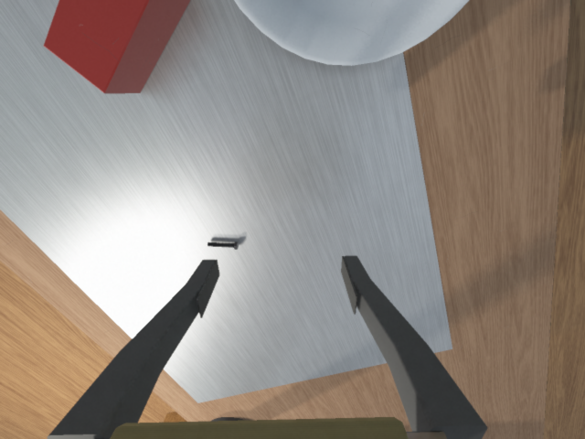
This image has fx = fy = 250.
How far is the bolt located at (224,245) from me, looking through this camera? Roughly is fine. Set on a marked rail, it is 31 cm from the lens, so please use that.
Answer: 31 cm
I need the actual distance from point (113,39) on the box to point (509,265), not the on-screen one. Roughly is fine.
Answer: approx. 48 cm
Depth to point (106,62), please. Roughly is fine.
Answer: approx. 18 cm
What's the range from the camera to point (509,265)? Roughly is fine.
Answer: approx. 32 cm
